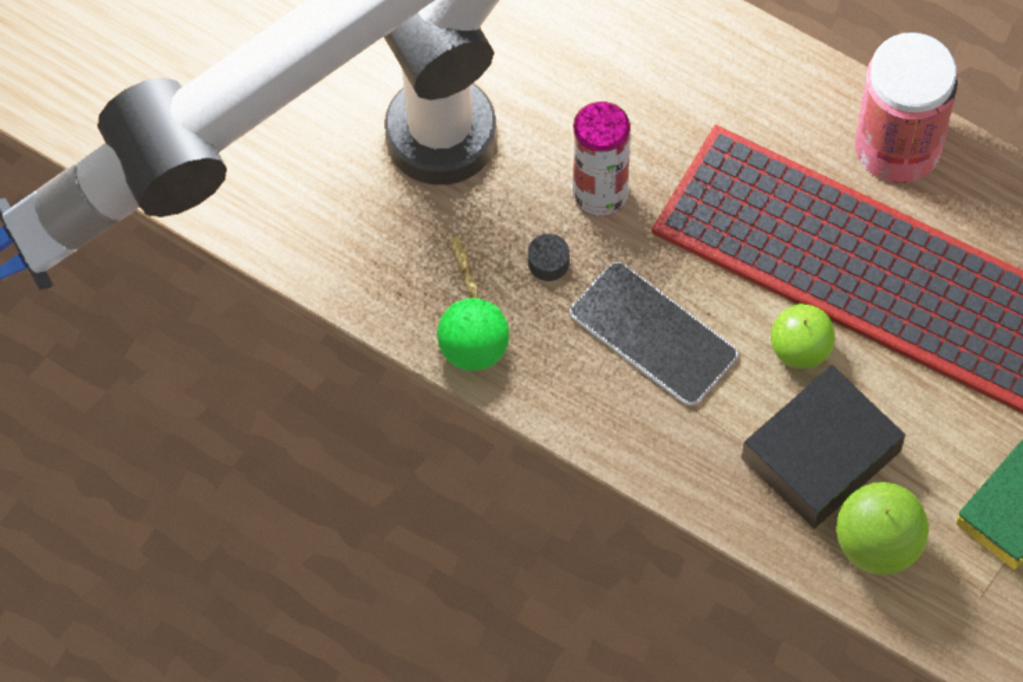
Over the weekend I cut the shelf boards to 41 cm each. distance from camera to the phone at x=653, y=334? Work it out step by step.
Real span ≈ 7.3 cm
Endpoints: (630, 364), (675, 304)
Apparent span = sqrt((675 - 630)^2 + (364 - 304)^2) = 75 px
Focal length ≈ 2800 px
Depth = focal length * real span / apparent span = 2800 * 7.3 / 75 = 272.5 cm
